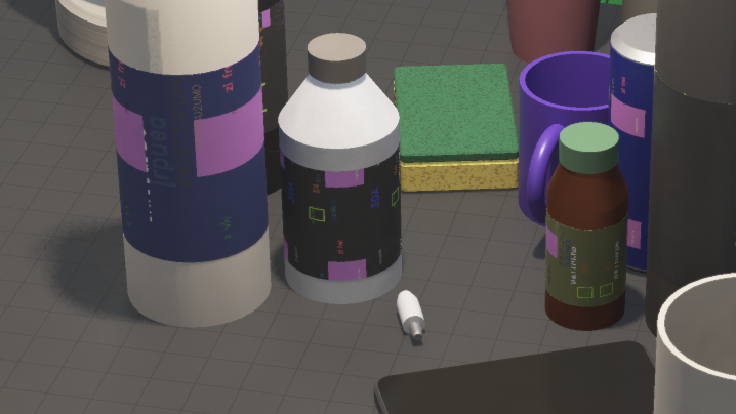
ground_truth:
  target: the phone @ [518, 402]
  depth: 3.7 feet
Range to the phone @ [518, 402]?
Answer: 3.7 feet
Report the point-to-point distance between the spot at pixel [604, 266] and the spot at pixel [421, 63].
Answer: approximately 0.8 feet
